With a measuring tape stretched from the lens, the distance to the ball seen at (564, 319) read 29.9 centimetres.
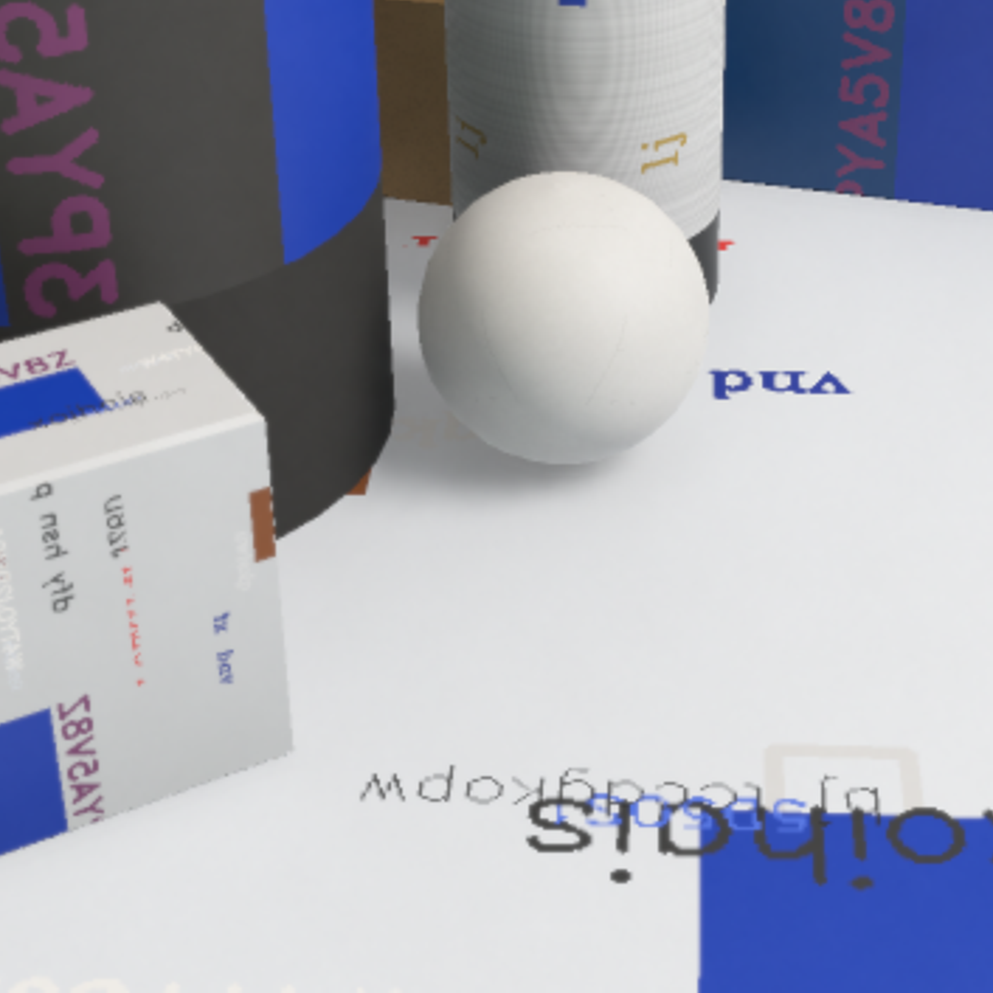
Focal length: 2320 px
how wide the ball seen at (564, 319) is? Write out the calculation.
Depth ≈ 29.9 cm, as given
Edge pixels: (460, 421), (665, 216)
Apparent size = √((665 - 460)² + (421 - 216)²) = 290 px
True size = depth × apparent size / focal length = 29.9 × 290 / 2320 = 3.7 cm
